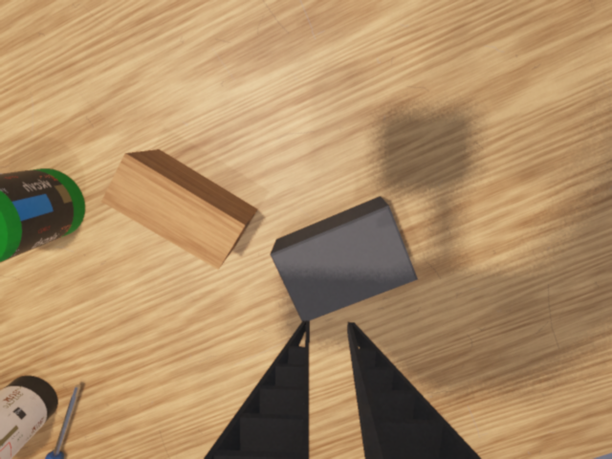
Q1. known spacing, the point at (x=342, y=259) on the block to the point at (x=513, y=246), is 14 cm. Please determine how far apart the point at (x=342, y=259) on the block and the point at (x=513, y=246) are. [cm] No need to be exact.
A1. 14 cm.

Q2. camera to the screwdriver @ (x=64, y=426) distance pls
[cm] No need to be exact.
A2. 35 cm.

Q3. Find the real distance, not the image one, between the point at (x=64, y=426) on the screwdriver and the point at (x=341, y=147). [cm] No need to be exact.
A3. 34 cm.

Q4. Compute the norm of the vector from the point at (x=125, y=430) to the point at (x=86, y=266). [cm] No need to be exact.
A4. 16 cm.

